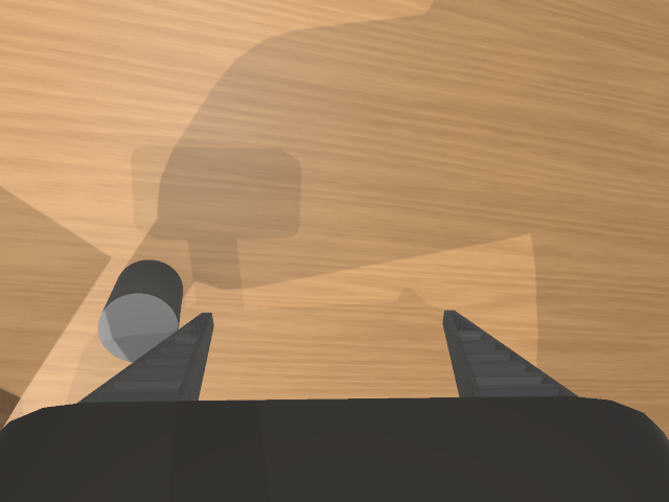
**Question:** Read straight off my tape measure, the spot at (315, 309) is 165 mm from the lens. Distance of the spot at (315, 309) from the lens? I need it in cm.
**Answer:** 16.5

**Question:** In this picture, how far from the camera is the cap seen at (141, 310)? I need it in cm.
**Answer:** 12.6

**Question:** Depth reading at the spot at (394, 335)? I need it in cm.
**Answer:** 17.5

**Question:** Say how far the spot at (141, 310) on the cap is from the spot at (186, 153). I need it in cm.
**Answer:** 4.5

